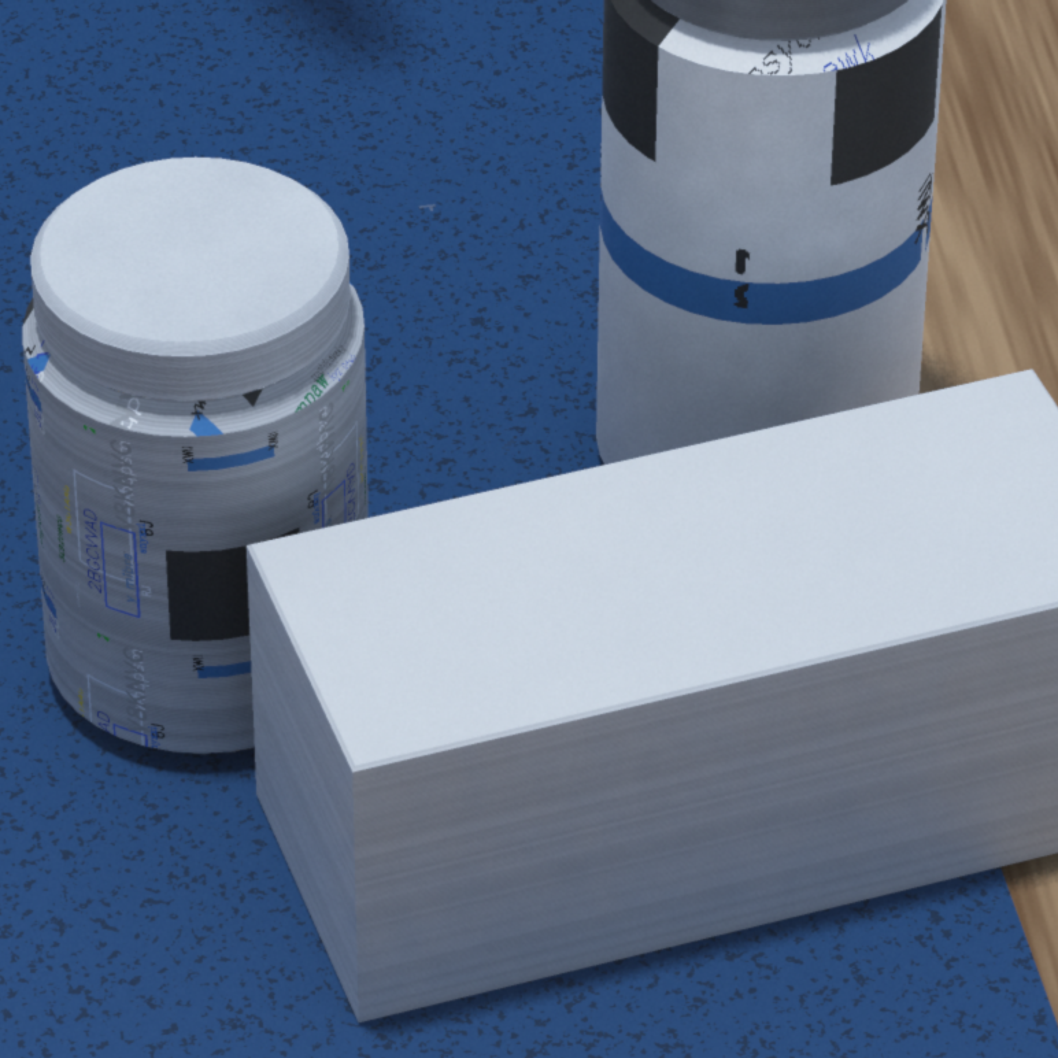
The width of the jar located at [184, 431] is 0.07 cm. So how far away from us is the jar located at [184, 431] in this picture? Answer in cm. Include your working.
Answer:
0.07 cm can't be right, so I'll go by the picture.
True span ~ 6.7 cm
Endpoints: (31, 460), (366, 450)
Span in the image = sqrt((366 - 31)**2 + (460 - 450)**2) = 335 px
Focal length ~ 5340 px
Depth = focal length * true span / span in the image = 5340 * 6.7 / 335 = 106.8 cm
